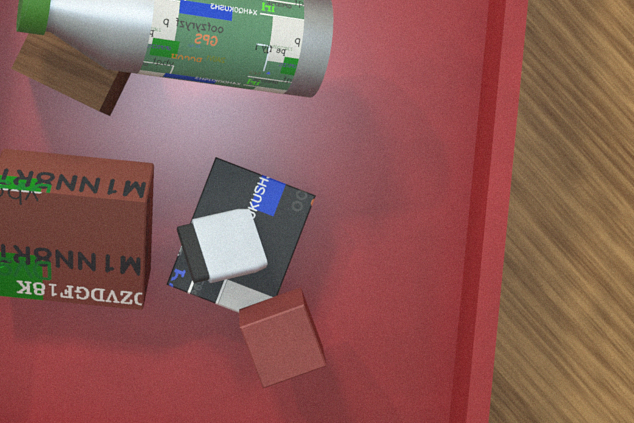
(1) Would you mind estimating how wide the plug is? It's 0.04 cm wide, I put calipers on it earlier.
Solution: 0.04 cm can't be right. It looks like about 0.04 m.
